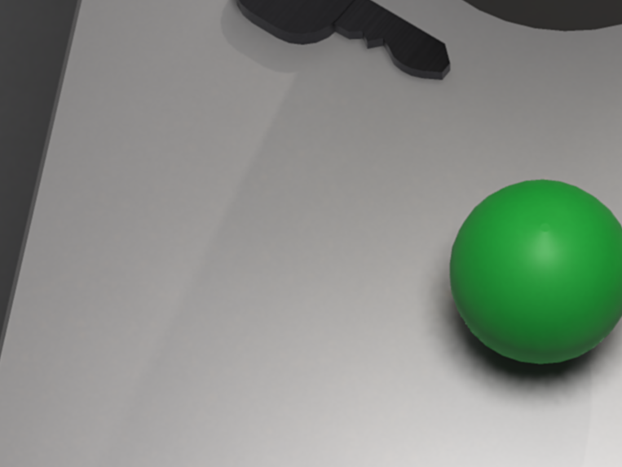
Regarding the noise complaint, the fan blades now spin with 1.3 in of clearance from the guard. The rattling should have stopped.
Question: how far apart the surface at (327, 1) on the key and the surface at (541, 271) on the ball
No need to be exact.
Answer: Approximately 3 in

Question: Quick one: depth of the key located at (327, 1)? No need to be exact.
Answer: Approximately 15 in

